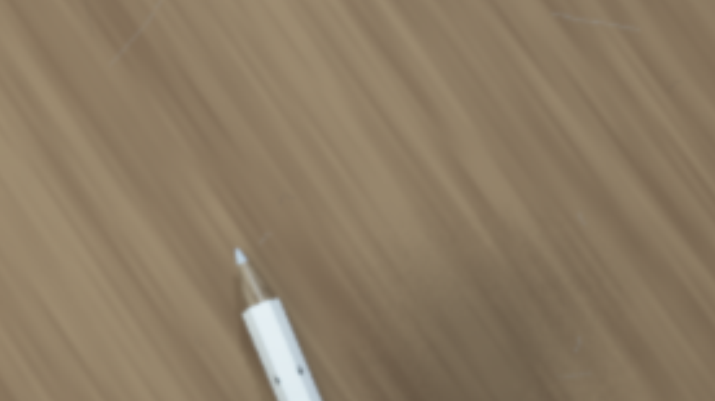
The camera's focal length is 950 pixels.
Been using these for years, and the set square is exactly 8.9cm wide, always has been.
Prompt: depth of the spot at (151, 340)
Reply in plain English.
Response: Roughly 22cm.

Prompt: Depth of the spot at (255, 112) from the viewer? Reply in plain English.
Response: Estimated at 23.2cm.

